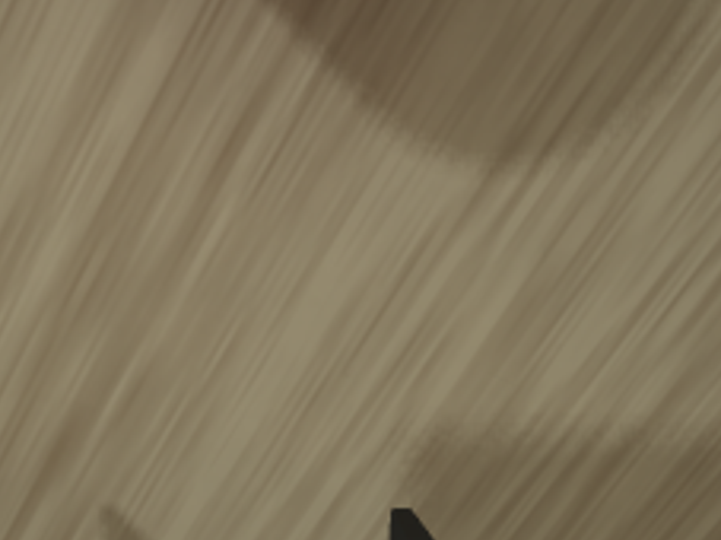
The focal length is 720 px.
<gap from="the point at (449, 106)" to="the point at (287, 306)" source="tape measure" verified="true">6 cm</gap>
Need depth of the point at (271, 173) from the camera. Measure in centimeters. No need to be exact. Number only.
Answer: 18
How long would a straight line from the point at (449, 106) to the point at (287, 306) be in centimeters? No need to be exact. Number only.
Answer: 6
